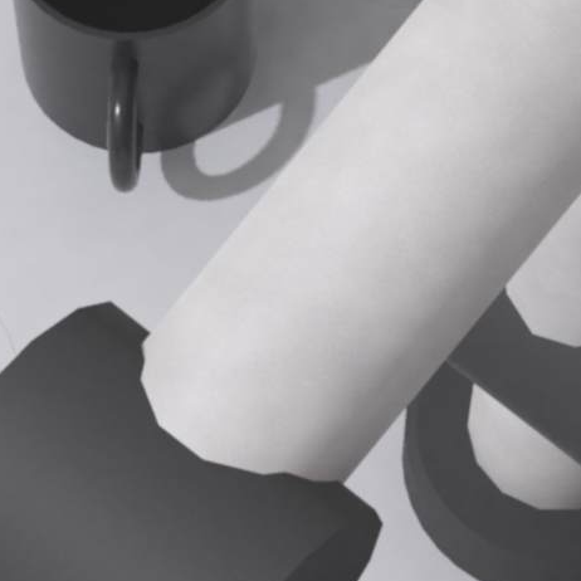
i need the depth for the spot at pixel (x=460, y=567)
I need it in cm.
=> 118 cm.
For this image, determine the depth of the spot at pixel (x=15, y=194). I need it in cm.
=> 124.8 cm.
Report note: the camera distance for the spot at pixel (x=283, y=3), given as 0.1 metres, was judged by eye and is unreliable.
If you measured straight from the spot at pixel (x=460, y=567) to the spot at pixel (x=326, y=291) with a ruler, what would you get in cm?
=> 38 cm.
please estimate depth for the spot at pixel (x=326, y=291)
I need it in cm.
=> 81.7 cm.
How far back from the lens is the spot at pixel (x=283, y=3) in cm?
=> 128.4 cm.
